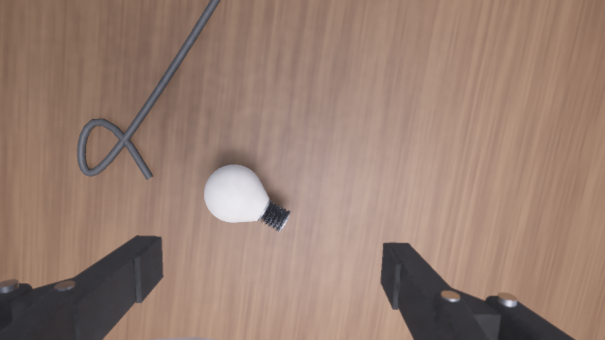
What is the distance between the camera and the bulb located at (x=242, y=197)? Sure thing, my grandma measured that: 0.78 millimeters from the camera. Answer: I think there's been a mix-up: it looks like 212 millimeters, not 0.78 millimeters.
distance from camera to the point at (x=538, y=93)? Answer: 242 millimeters.
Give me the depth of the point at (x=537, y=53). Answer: 238 millimeters.
